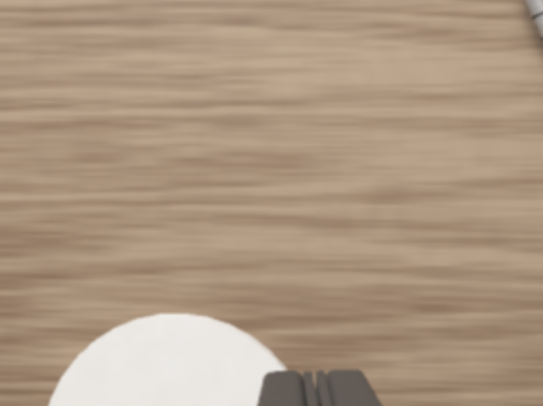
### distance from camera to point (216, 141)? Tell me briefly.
Roughly 22.9 cm from the viewpoint.

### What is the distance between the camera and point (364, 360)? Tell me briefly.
It's about 23.7 cm away.

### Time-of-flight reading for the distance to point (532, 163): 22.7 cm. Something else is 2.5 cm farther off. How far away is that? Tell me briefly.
It works out to 25.2 cm.

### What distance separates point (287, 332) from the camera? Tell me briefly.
23.6 cm.

